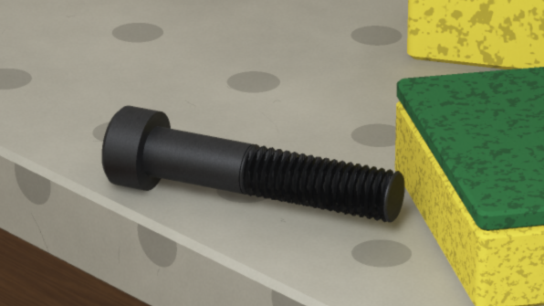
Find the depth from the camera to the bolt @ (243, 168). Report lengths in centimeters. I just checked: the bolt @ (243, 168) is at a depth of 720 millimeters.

72 centimetres

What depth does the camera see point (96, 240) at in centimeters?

74.1 centimetres

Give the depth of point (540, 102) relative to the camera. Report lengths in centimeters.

72.4 centimetres

